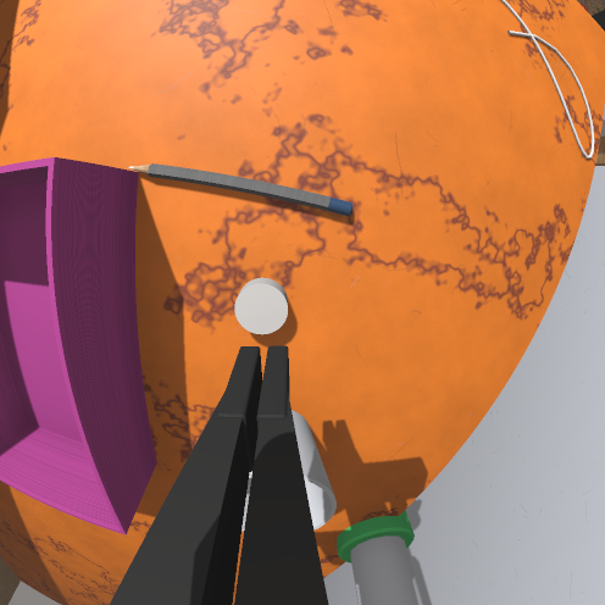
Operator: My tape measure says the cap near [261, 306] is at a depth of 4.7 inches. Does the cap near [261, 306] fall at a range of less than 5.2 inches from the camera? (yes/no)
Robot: Yes.
